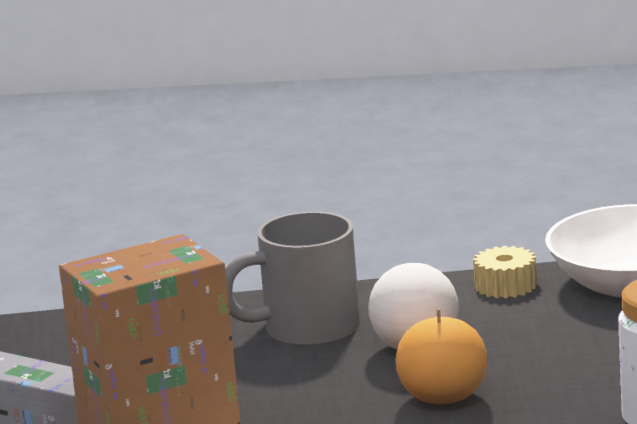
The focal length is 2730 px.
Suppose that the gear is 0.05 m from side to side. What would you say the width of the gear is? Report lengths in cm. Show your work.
Real span: about 5.0 cm (from the question)
There's nothing to calculate: the width is 5.0 cm.
